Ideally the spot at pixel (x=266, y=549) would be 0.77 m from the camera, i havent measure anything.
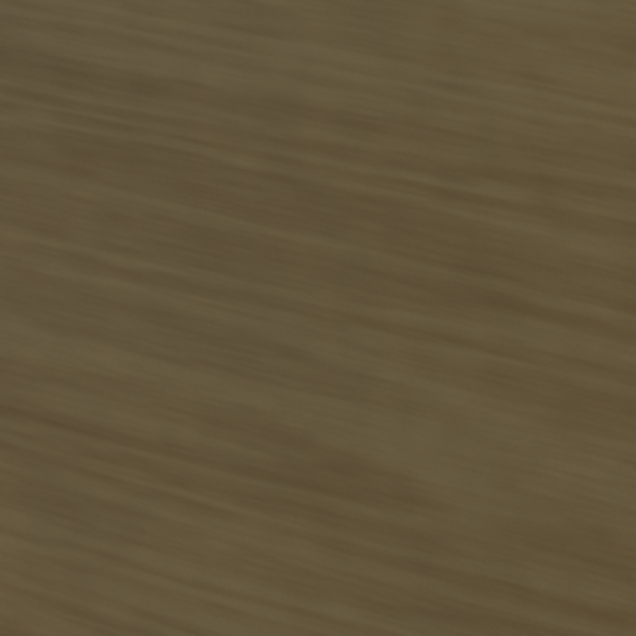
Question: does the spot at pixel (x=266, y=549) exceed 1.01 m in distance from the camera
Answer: yes

